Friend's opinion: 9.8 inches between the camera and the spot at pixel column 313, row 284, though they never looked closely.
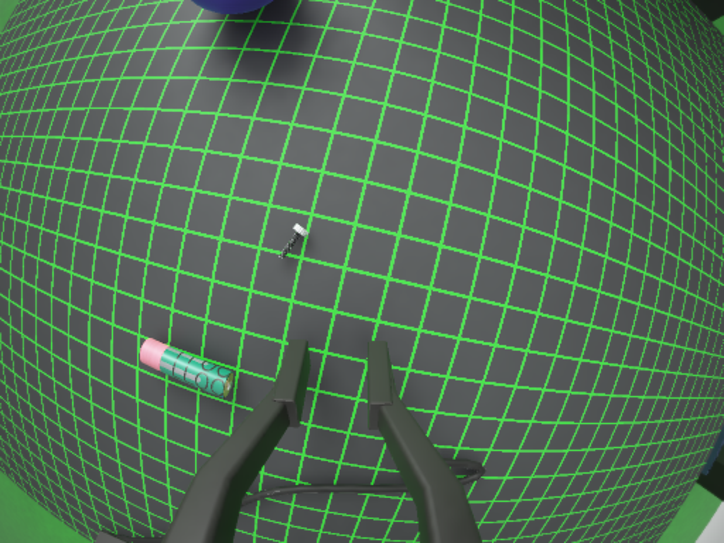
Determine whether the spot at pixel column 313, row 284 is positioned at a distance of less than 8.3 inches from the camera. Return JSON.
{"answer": true}

